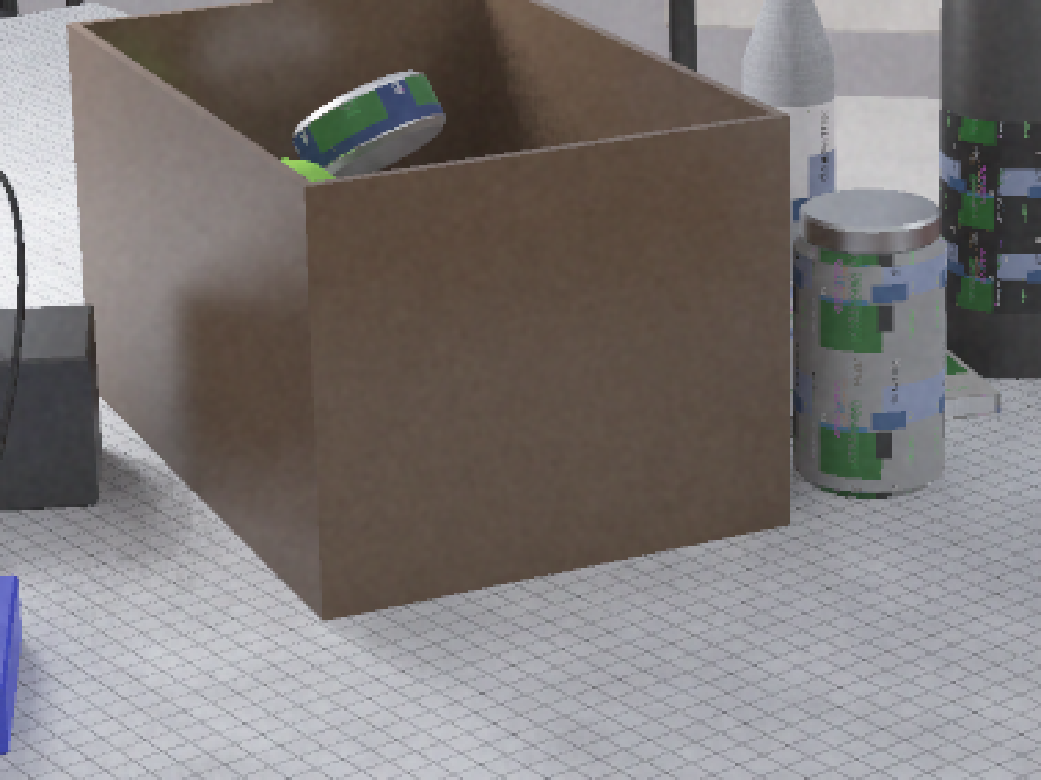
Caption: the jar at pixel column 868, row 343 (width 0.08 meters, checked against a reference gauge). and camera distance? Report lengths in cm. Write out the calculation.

Real size = 8.0 cm (from the question)
Opposite edges: (794, 344), (943, 344)
Apparent size = 943 - 794 = 149 px
Focal length ~ 3180 px
Depth = focal length * real size / apparent size = 3180 * 8.0 / 149 = 170.7 cm
